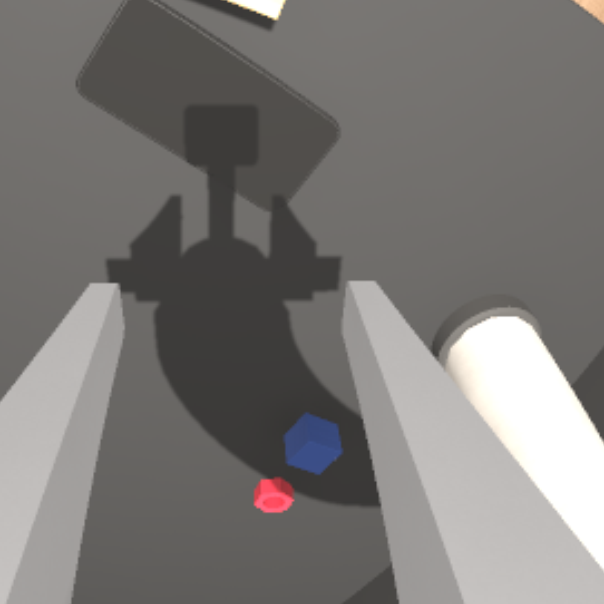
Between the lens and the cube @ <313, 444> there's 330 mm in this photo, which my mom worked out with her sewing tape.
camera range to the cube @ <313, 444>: 330 mm
